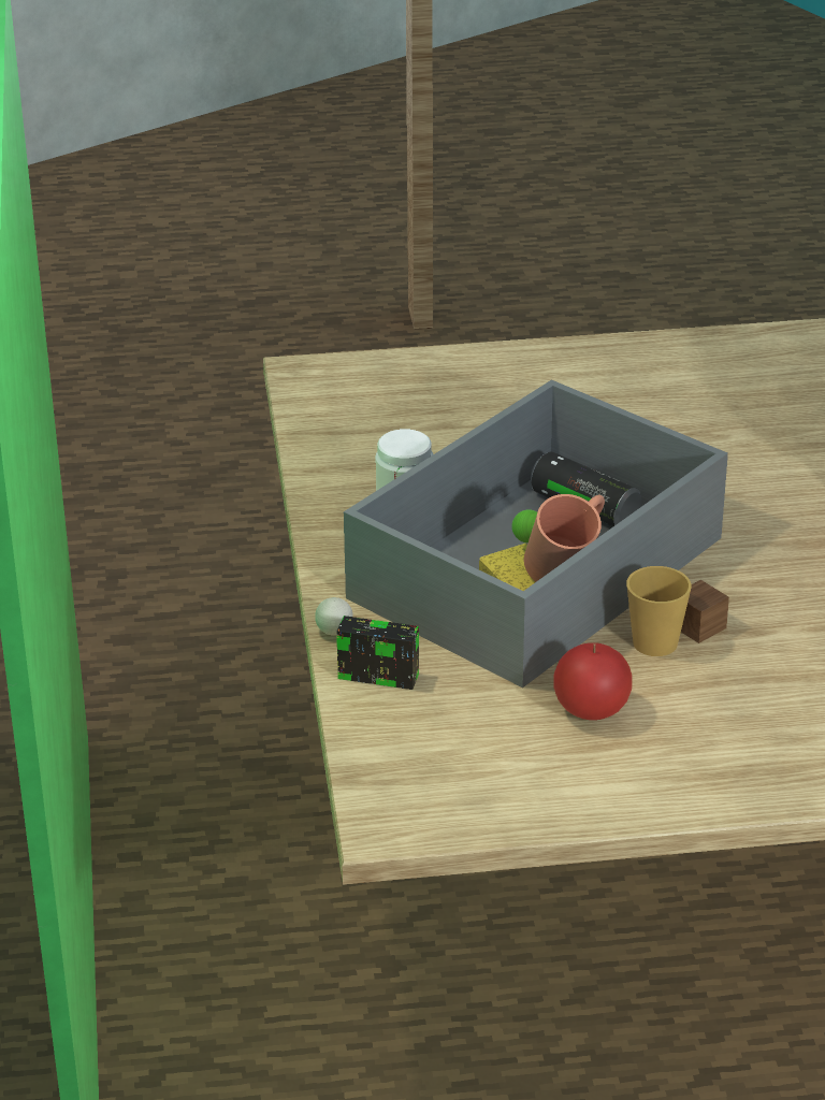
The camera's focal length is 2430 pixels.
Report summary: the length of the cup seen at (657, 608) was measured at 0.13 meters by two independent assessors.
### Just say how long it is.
0.13 meters

